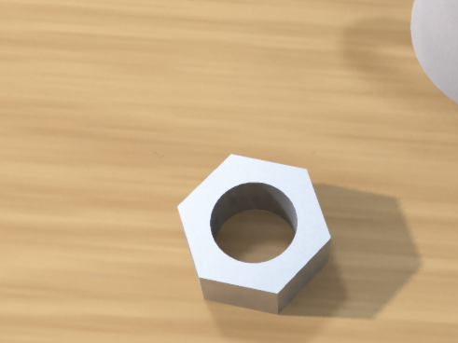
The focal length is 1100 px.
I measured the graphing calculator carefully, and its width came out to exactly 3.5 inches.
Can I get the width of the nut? About 1.5 inches
